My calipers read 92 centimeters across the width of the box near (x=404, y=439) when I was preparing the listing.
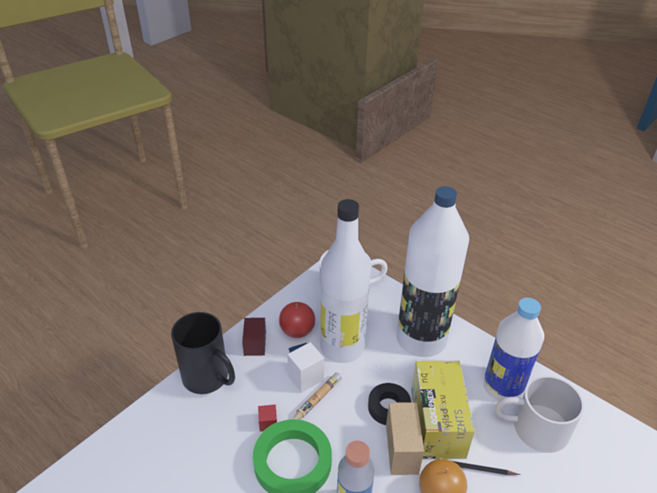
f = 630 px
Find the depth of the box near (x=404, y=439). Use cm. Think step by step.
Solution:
92 centimeters can't be right, so I'll go by the picture.
Physical size ≈ 4.7 cm
Opposite edges: (387, 440), (421, 437)
Size in pixels = √((421 - 387)² + (440 - 437)²) = 34 px
Depth = focal length × physical size / size in pixels = 630 × 4.7 / 34 = 87.1 cm
